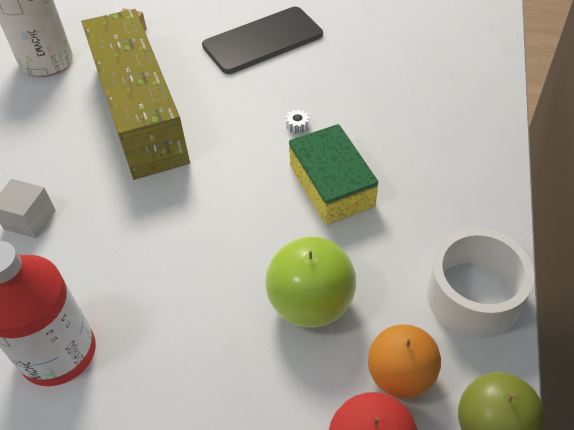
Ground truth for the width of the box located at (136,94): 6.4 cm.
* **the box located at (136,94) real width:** 6.4 cm
